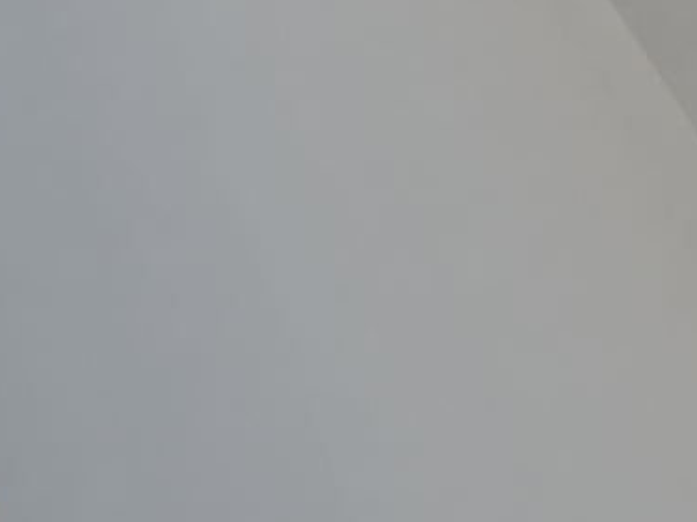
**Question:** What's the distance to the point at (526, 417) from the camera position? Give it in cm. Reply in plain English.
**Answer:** The point at (526, 417) has a depth from the camera of 12.8 cm.

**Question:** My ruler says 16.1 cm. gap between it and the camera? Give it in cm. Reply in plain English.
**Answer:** The depth of the point at (526, 417) is 16.1 cm.

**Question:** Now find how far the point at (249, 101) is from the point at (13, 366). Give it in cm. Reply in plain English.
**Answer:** A string stretched from the point at (13, 366) to the point at (249, 101) would measure 3.9 cm.

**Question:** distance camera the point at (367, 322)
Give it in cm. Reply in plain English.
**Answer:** The camera sees the point at (367, 322) at a depth of 17.1 cm.

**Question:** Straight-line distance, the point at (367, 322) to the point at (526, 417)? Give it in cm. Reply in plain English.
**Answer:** The segment joining the point at (367, 322) and the point at (526, 417) has a length of 1.9 cm.

